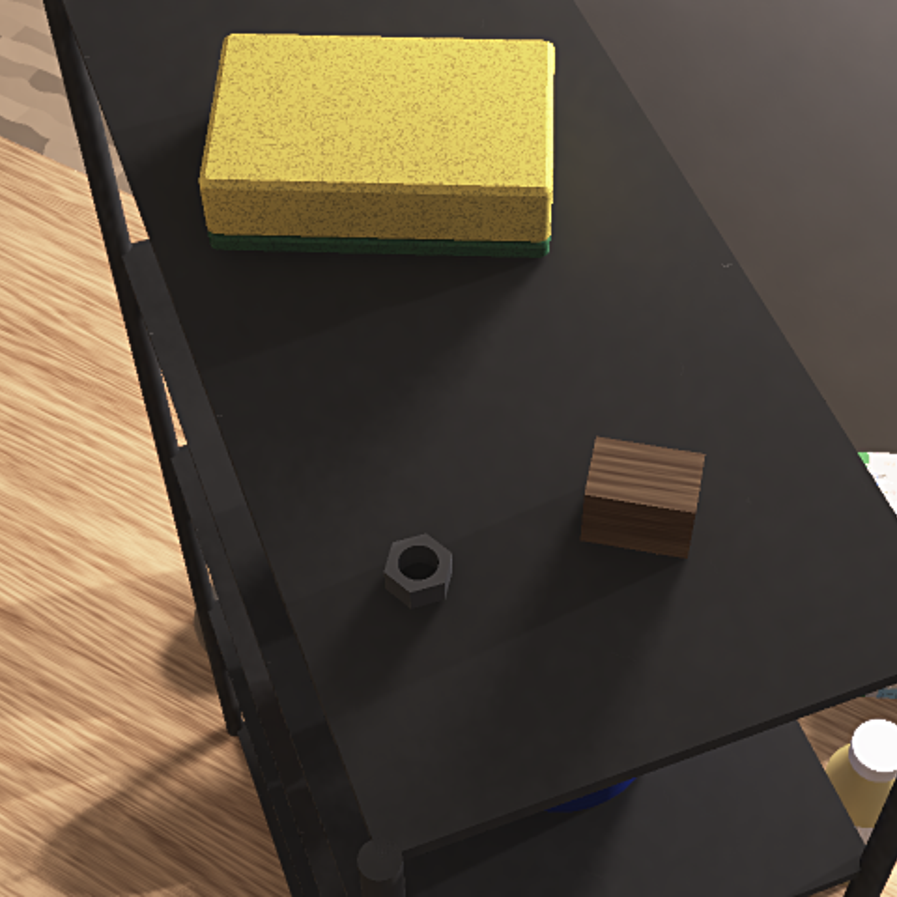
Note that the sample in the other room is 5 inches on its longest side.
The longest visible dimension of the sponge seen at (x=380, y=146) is 4 inches.
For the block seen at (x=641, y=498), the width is 1 inch.
